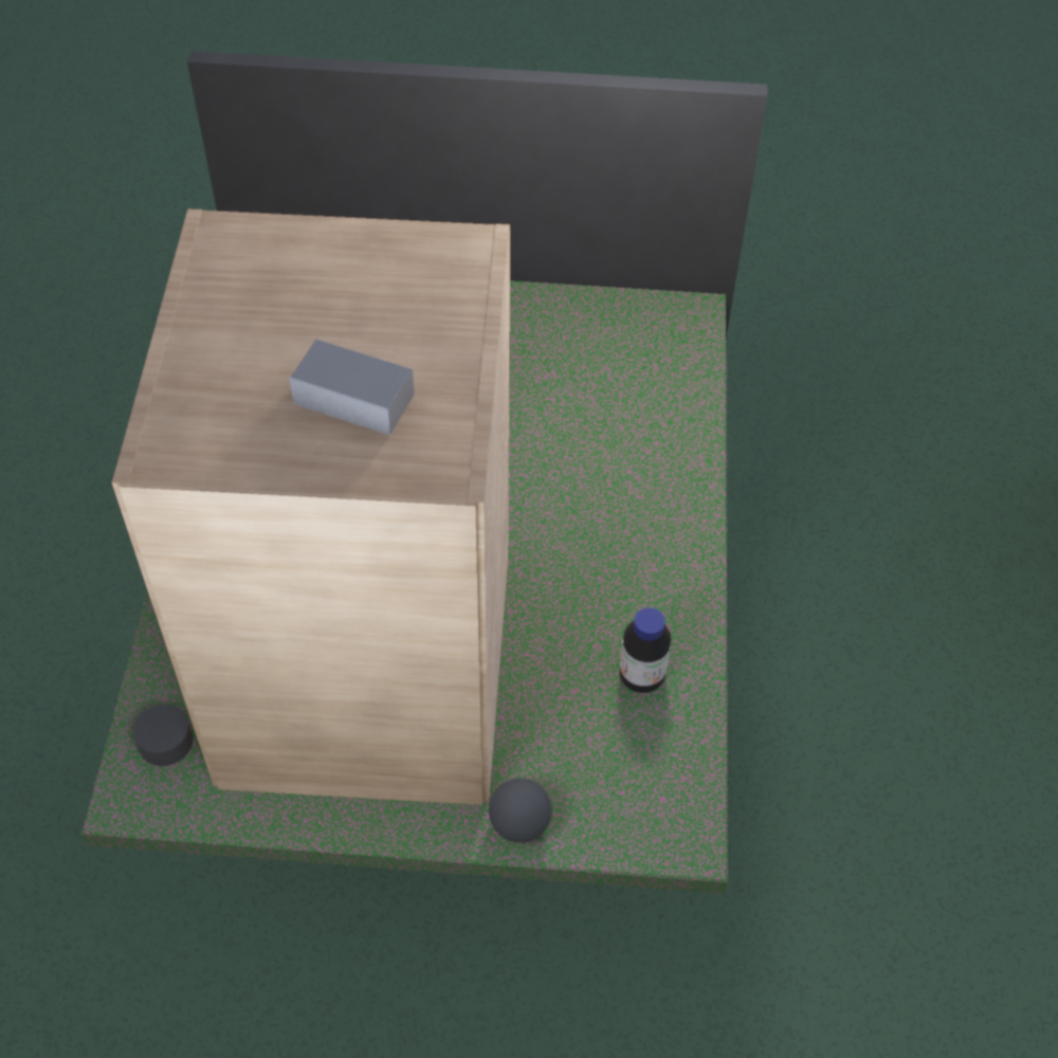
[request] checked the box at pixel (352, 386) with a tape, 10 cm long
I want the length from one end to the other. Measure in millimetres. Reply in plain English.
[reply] 100 millimeters.
